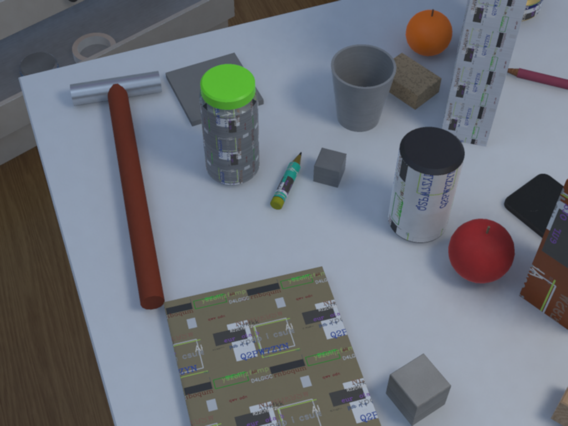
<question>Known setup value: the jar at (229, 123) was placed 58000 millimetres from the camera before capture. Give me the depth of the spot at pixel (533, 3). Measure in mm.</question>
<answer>1156 millimetres</answer>
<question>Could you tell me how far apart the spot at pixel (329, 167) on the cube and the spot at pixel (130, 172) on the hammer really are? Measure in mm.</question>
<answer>225 millimetres</answer>
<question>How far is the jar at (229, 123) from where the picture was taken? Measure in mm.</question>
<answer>58000 millimetres can't be right. It looks like about 910 millimetres.</answer>
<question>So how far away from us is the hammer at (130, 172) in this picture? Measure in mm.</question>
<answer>974 millimetres</answer>
